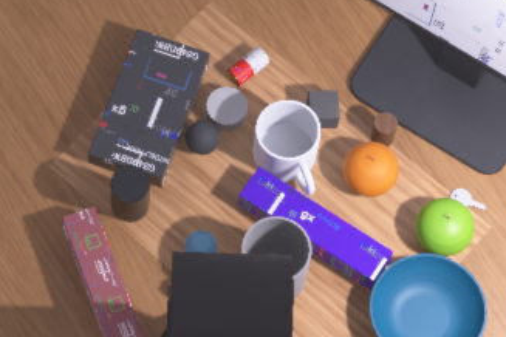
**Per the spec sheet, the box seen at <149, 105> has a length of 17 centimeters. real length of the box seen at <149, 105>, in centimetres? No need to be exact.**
17 centimeters

